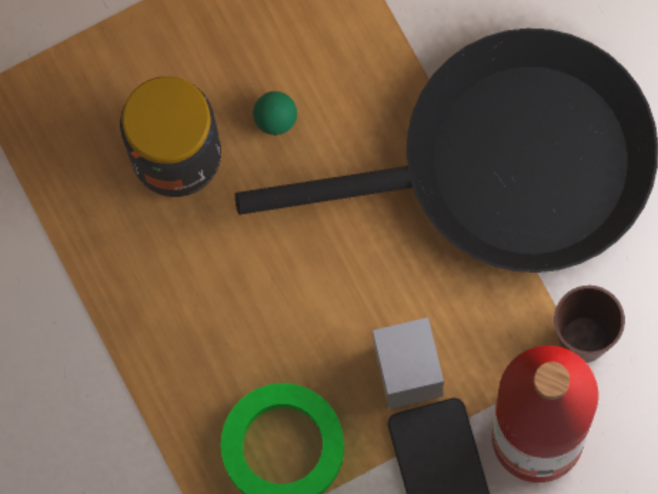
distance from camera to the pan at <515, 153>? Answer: ~10.2 ft
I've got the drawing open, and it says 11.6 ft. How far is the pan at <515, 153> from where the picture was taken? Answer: 11.6 ft
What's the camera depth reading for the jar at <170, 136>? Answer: ~11.1 ft
